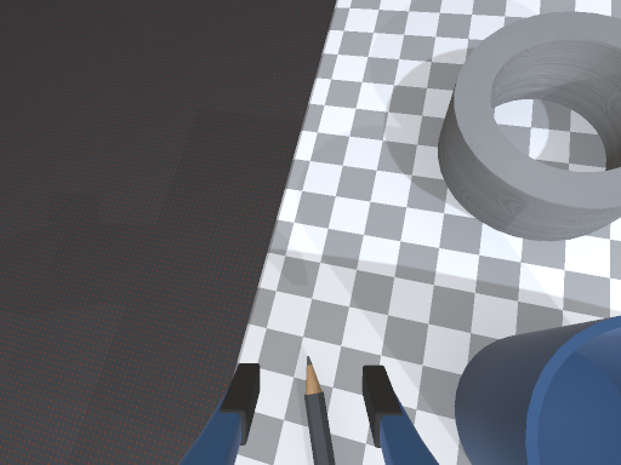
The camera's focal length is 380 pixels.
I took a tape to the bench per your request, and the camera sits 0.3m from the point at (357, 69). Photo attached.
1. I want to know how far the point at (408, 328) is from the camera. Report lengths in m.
0.233 m
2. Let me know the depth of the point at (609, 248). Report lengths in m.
0.231 m
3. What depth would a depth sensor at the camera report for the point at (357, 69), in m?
0.3 m
